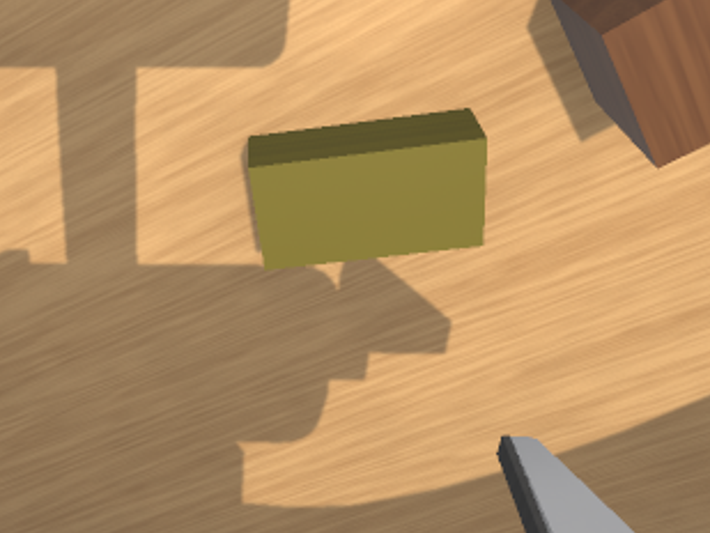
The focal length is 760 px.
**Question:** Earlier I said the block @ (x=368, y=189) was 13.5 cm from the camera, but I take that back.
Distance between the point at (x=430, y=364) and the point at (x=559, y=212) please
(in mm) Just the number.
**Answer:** 61

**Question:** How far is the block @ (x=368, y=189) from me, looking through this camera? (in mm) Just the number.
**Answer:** 180

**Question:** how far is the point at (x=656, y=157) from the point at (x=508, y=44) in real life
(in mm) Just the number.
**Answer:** 42

